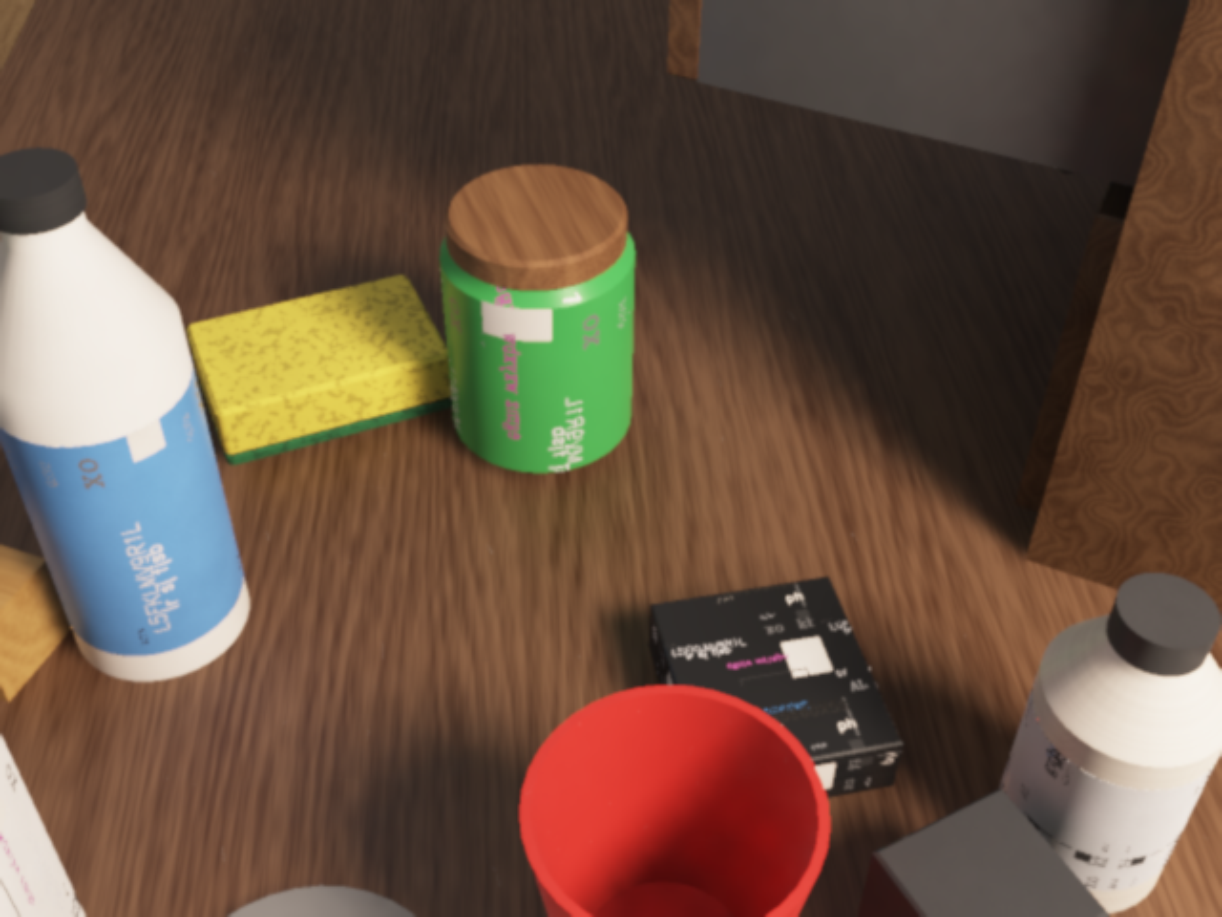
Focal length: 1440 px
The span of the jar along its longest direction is 13.3 centimetres.
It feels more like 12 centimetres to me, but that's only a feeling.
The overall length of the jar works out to 13.3 centimetres.
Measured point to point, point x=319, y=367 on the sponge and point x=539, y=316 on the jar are 12.5 centimetres apart.
